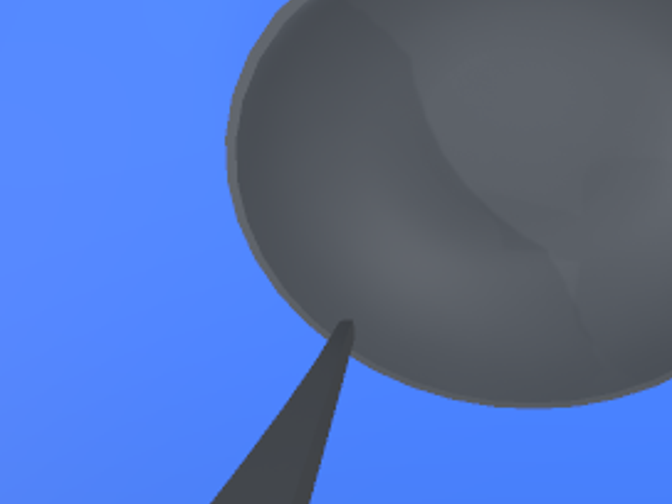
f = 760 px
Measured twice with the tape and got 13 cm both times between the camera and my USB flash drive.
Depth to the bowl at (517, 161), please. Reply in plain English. The distance between the lens and the bowl at (517, 161) is 24.3 cm.
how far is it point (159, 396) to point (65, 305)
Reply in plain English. Between point (159, 396) and point (65, 305), the distance is 5.8 cm.
